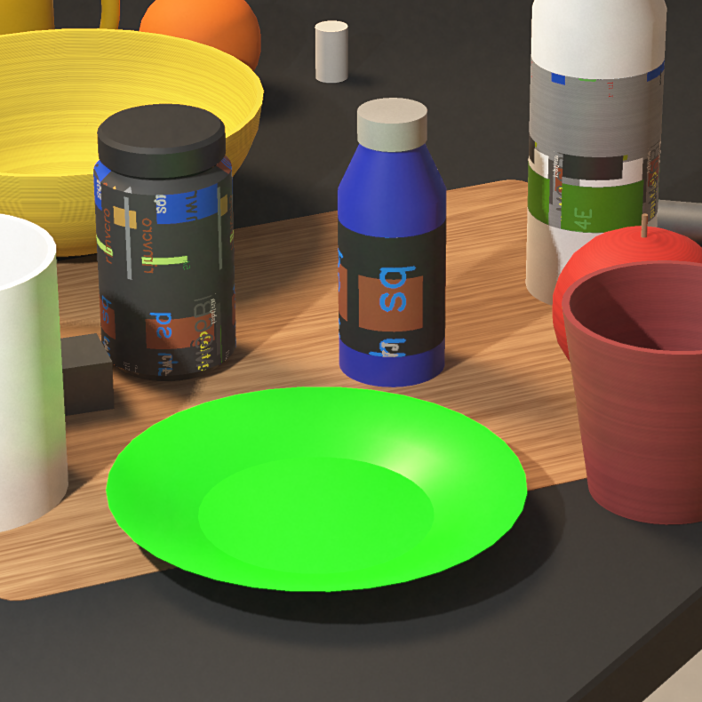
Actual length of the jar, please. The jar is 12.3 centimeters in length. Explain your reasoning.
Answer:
Real size ≈ 12.3 cm (given)
So the length is 12.3 cm.
